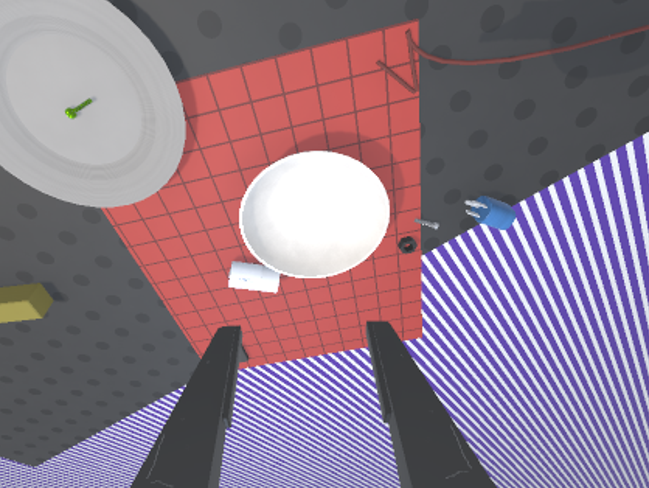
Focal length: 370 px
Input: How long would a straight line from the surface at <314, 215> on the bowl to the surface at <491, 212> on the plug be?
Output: Approx. 19.5 centimeters.
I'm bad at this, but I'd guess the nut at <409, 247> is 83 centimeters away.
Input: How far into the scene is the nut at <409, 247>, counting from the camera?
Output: Approx. 48 centimeters.
